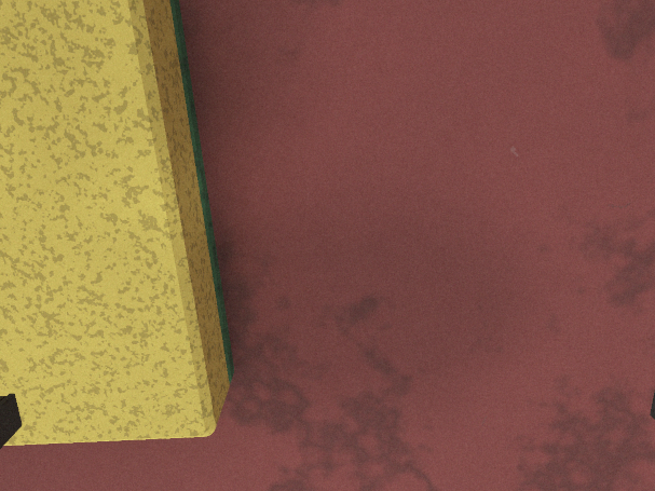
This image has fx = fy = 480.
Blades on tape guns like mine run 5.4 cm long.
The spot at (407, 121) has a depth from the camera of 11.6 cm.
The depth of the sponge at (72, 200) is 9.6 cm.
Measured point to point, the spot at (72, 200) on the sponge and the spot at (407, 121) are 7.7 cm apart.
